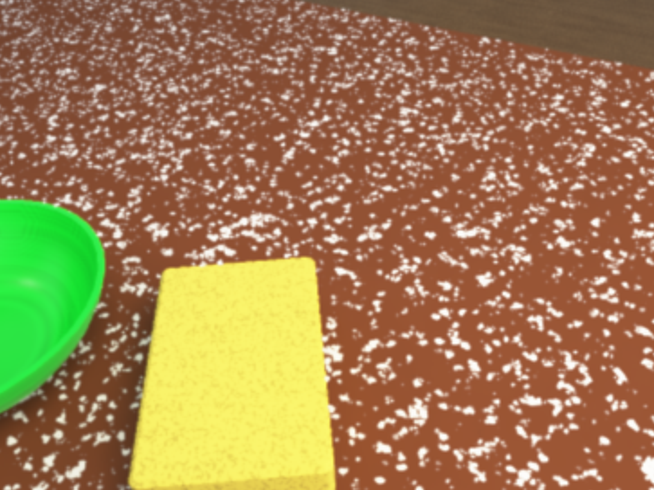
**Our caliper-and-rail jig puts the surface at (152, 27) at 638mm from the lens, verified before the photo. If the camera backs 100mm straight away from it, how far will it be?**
738mm

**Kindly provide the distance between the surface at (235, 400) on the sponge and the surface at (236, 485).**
32mm

